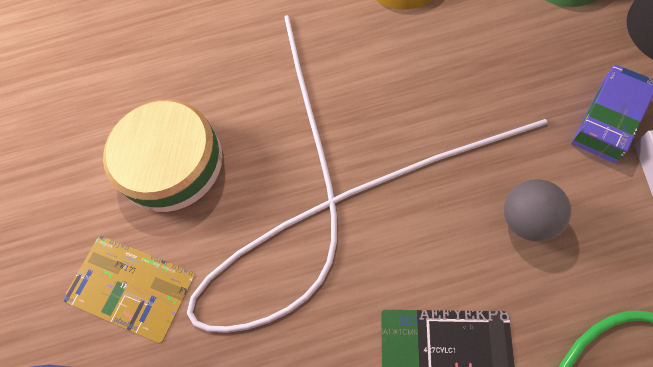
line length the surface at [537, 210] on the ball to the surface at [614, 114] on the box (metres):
0.109
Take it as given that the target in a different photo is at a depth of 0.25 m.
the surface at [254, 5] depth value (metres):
0.472
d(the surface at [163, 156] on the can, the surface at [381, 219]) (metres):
0.169
